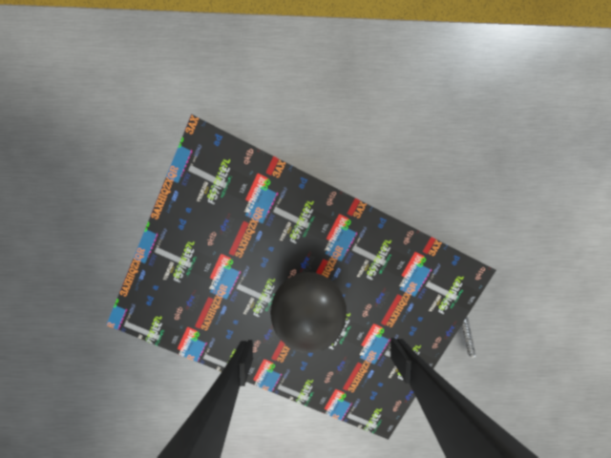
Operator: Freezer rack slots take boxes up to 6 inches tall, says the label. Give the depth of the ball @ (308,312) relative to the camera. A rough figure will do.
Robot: 5 inches
